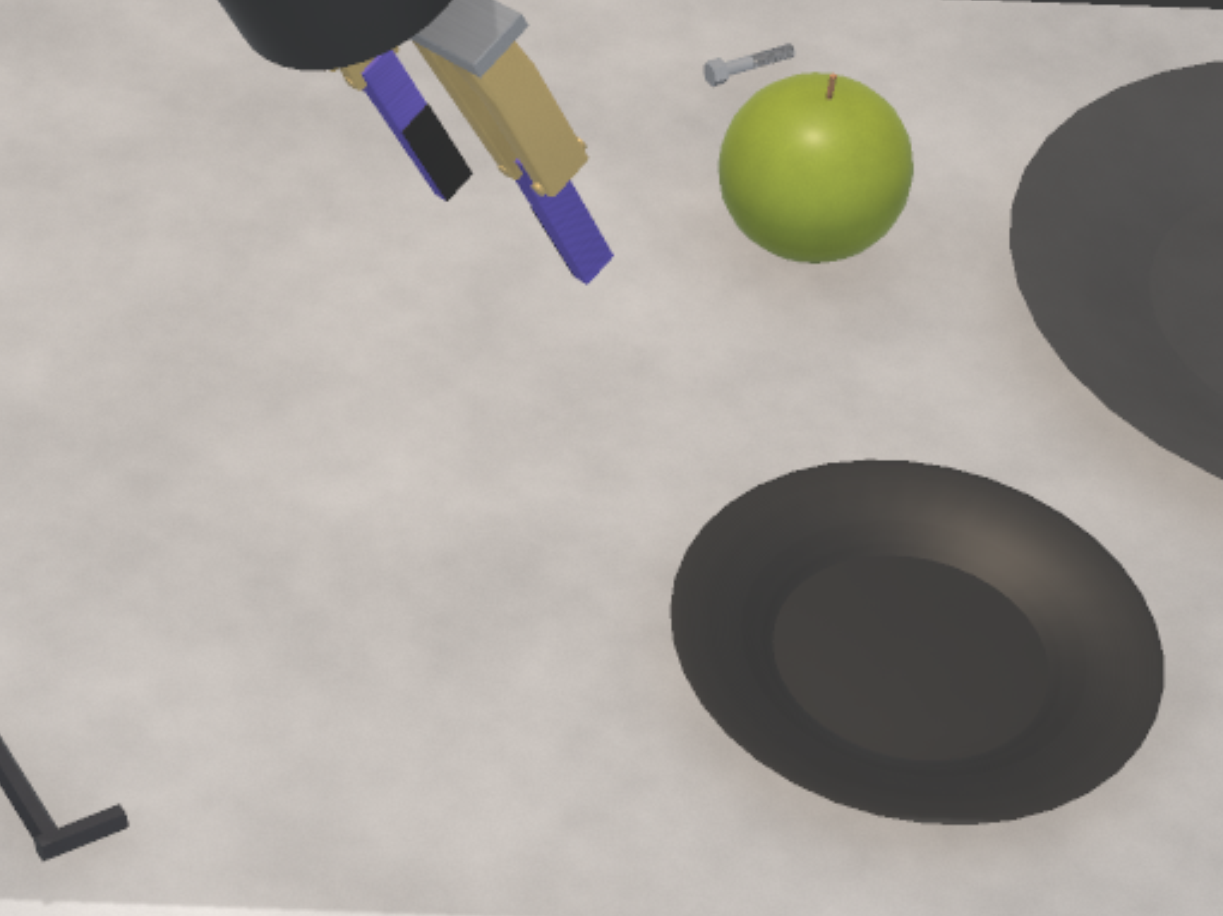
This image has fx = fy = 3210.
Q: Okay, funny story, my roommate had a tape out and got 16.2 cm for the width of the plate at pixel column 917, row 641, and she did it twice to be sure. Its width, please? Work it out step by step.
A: True size = 16.2 cm (your figure)
There's nothing to calculate: the width is 16.2 cm.
